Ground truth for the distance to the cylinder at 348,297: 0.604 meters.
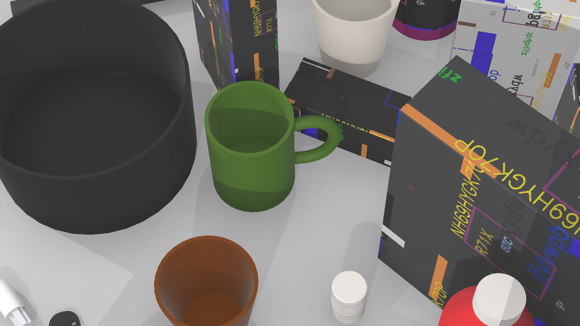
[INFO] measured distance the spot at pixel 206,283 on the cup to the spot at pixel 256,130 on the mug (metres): 0.108
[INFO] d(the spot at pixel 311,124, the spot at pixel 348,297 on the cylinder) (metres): 0.104
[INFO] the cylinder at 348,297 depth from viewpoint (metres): 0.604
